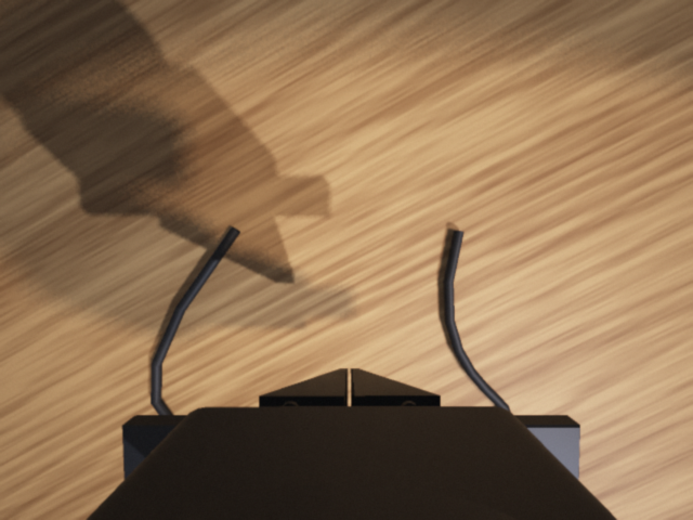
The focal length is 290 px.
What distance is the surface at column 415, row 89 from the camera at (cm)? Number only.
16.8

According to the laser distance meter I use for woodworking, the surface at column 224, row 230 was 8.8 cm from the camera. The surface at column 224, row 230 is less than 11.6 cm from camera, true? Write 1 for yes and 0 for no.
1

